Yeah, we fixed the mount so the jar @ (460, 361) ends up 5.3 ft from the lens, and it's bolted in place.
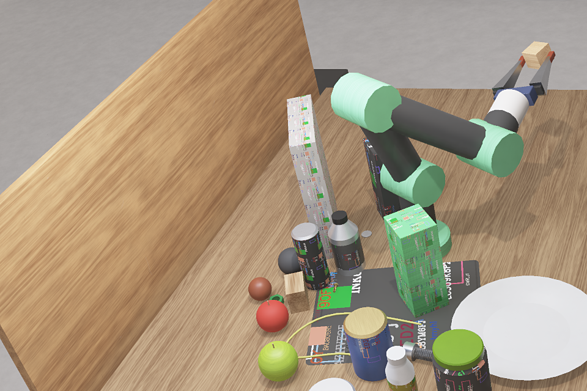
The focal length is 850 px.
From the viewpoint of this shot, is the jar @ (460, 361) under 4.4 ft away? no
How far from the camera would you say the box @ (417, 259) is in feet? 6.1 ft
